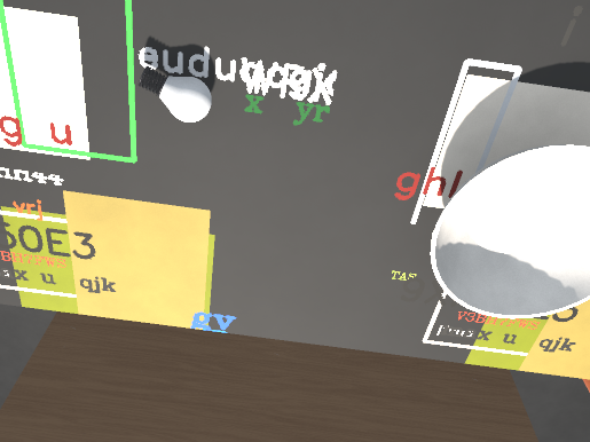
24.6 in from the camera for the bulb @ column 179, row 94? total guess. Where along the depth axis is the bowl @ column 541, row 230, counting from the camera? approximately 15 in
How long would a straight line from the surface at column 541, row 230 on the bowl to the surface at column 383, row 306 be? approximately 5.2 in
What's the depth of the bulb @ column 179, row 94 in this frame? approximately 12.2 in
